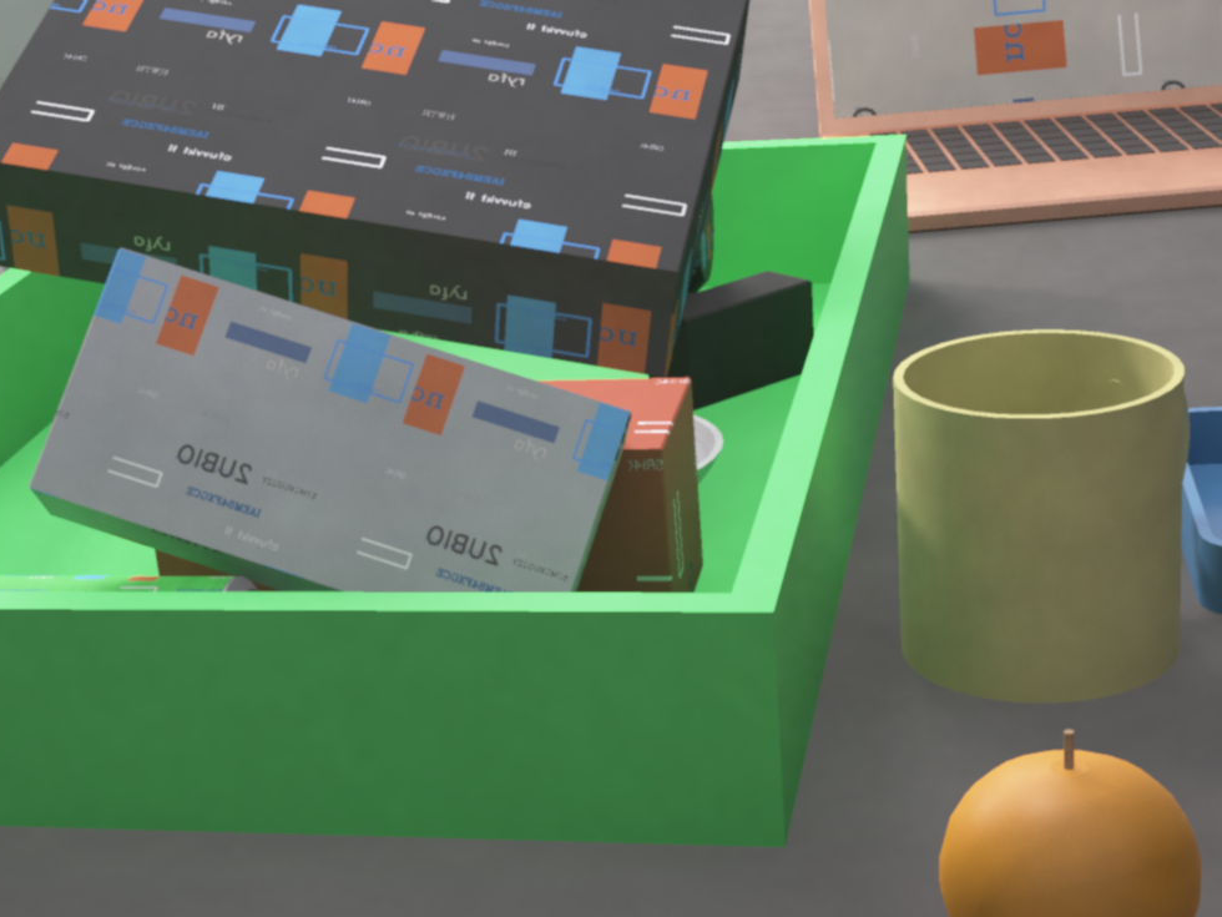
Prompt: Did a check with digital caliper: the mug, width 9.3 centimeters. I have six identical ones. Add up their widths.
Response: 55.8 centimeters

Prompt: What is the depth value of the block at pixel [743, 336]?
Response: 113 centimeters

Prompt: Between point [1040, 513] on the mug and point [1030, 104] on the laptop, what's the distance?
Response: 85.8 centimeters

